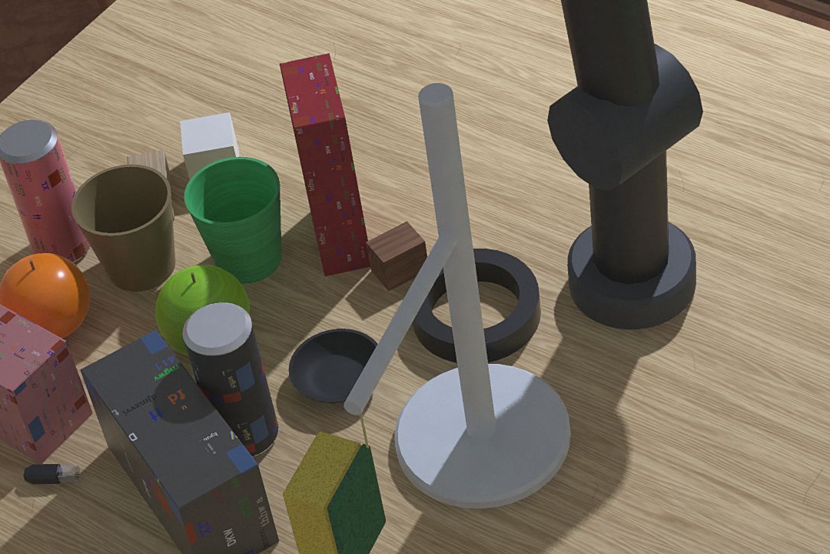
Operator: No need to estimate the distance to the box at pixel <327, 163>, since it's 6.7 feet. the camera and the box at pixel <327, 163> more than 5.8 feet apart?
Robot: Yes.
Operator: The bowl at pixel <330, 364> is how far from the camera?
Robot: 6.8 feet.
